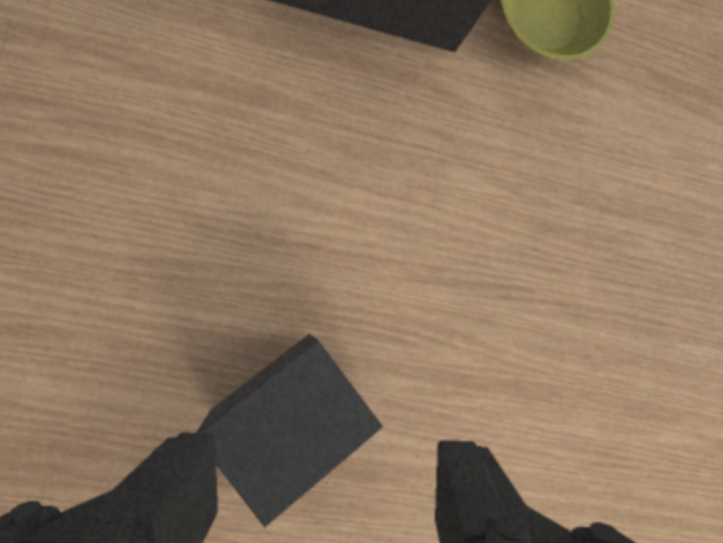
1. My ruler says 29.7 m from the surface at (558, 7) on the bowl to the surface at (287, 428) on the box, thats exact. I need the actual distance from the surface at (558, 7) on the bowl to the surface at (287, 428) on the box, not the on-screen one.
Roughly 29.7cm. The 29.7 m figure must have the wrong number or unit.
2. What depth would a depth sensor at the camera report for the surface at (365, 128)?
Maybe 25.6cm.
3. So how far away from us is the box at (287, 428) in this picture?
The depth is 18.5cm.
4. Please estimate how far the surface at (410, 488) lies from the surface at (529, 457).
approx 7.2cm
